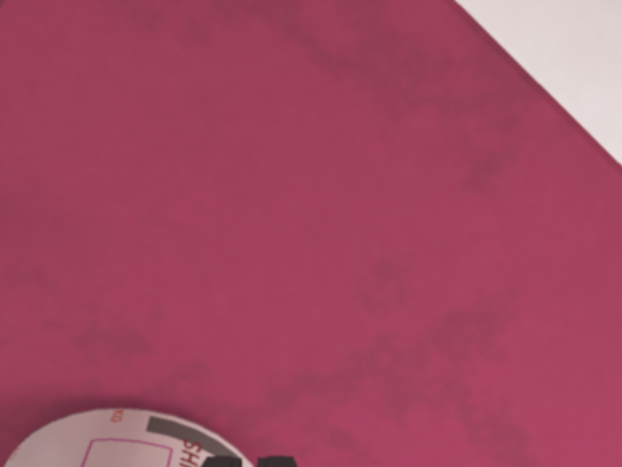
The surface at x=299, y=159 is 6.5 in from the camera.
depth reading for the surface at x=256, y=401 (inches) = 7.8
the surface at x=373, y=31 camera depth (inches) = 6
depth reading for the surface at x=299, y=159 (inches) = 6.5
